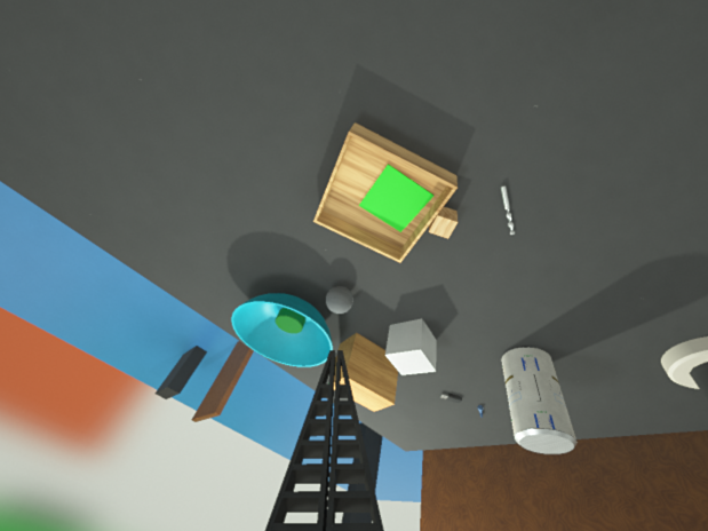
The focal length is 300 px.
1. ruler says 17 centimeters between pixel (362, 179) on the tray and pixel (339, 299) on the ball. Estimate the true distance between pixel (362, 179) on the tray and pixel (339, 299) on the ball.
Measured point to point, pixel (362, 179) on the tray and pixel (339, 299) on the ball are 17 centimeters apart.
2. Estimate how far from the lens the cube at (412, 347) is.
The camera is separated from the cube at (412, 347) by 42.3 centimeters.
